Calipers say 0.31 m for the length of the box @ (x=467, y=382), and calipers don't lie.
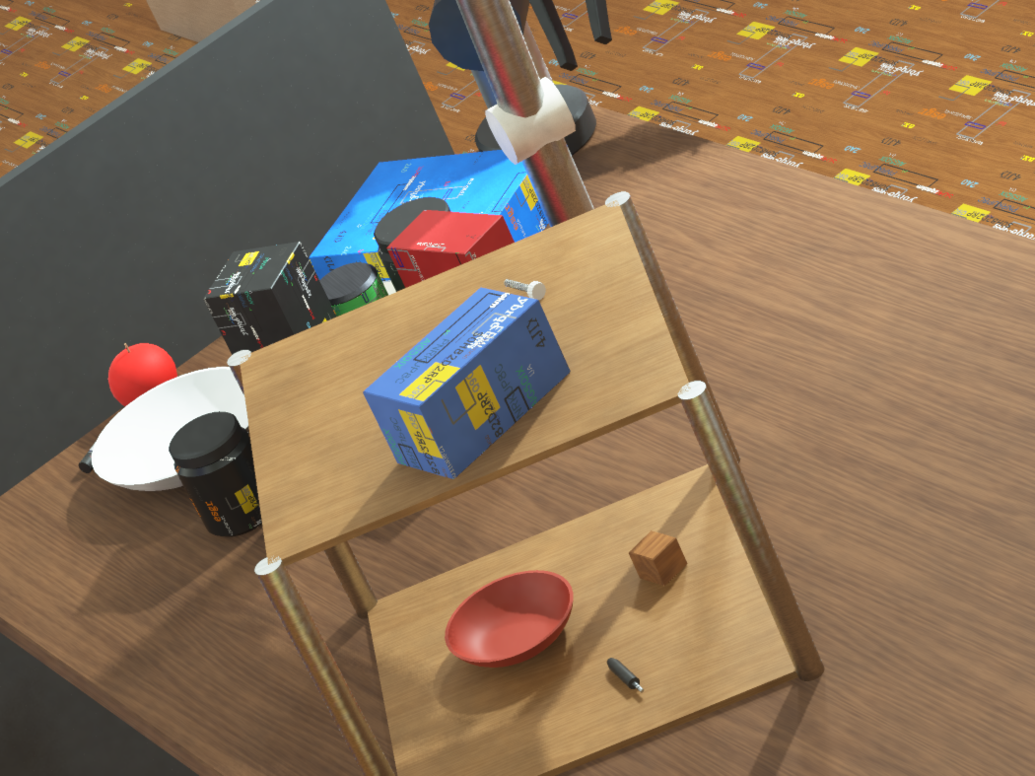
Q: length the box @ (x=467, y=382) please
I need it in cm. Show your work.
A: True size ≈ 31.0 cm, as given
There's nothing to calculate: the length is 31.0 cm.
